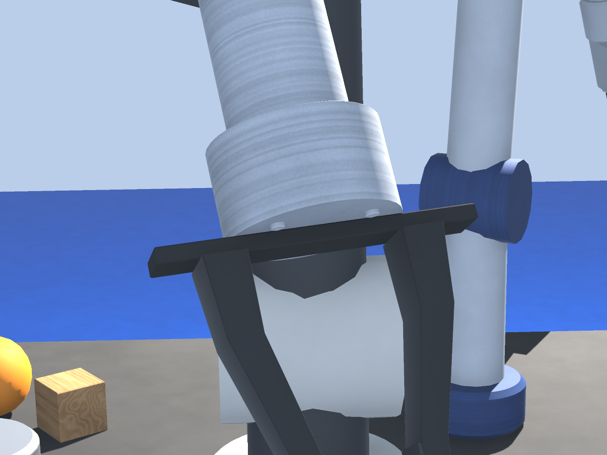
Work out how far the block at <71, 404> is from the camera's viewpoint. about 89.7 cm
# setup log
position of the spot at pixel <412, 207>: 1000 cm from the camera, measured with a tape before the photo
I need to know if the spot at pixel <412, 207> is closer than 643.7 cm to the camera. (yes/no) no
